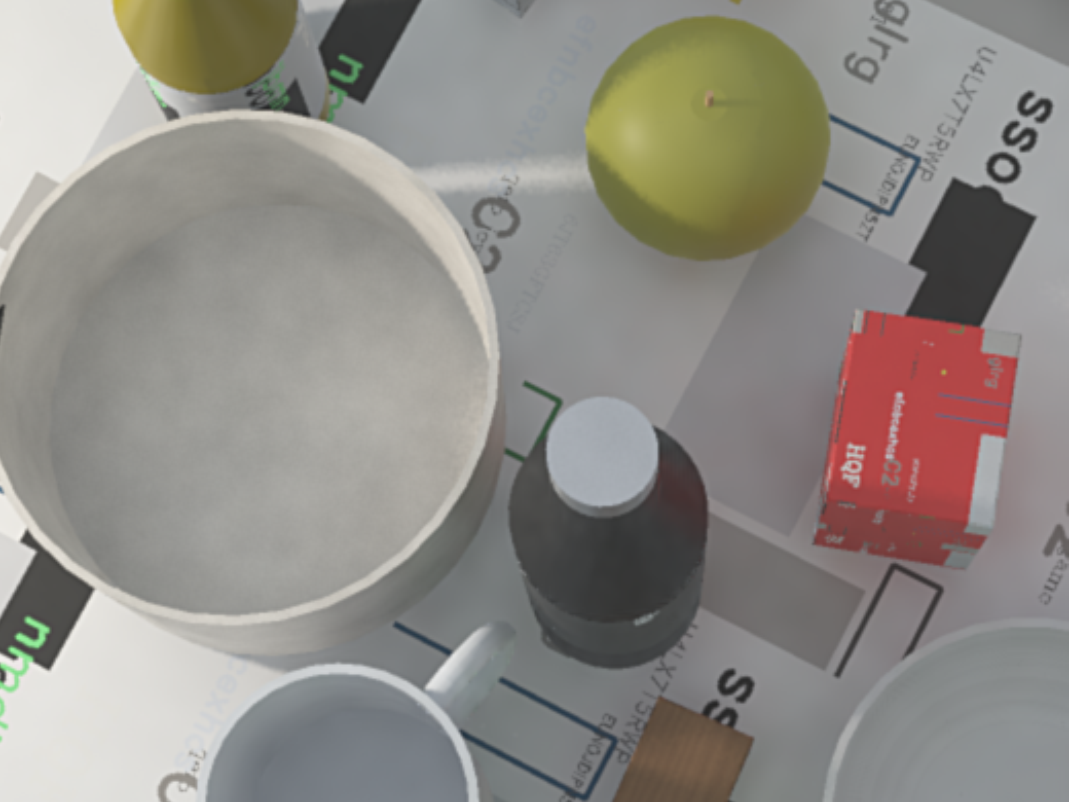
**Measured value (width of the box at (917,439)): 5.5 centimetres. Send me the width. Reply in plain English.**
The width of the box at (917,439) is 5.5 centimetres.

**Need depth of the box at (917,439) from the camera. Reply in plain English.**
Seen from the camera, the box at (917,439) lies at a depth of 92.6 centimetres.

